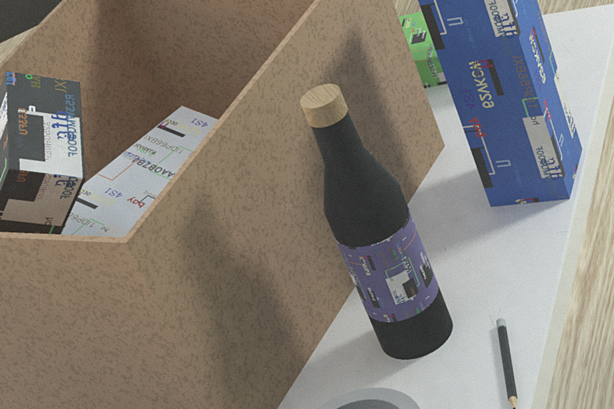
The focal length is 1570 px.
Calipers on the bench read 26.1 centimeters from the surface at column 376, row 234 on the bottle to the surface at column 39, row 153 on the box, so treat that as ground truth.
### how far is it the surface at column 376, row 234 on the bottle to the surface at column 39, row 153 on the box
26.1 centimeters

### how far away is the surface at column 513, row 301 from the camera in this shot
123.2 centimeters

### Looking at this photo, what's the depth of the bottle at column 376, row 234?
115.1 centimeters

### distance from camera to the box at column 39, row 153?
118.1 centimeters

